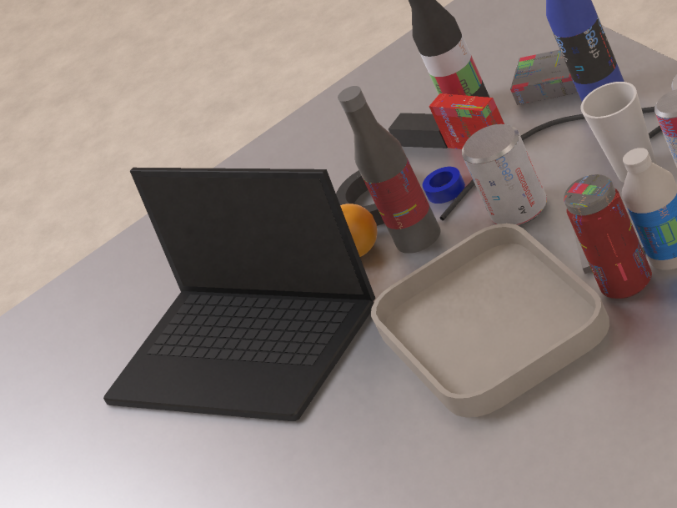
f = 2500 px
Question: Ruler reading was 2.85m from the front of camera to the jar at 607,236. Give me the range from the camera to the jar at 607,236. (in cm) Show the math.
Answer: Depth = 285.0 cm (your figure)
There's nothing to calculate: the depth is 285.0 cm.
